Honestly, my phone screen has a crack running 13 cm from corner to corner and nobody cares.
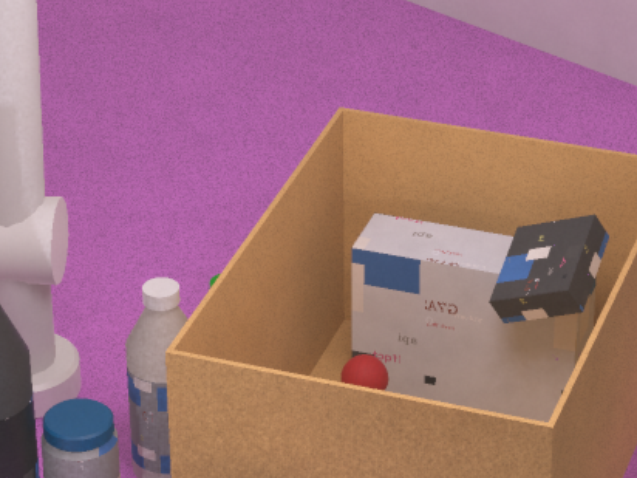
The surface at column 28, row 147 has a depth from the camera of 222 cm.
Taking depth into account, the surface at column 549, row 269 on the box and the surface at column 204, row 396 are 33 cm apart.
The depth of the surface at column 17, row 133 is 220 cm.
